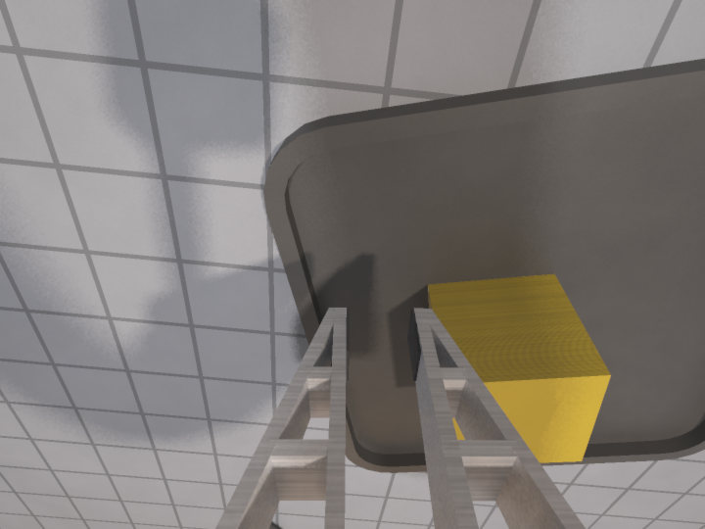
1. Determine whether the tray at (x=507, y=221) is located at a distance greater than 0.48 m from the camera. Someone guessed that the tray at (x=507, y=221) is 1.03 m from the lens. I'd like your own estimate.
Nope
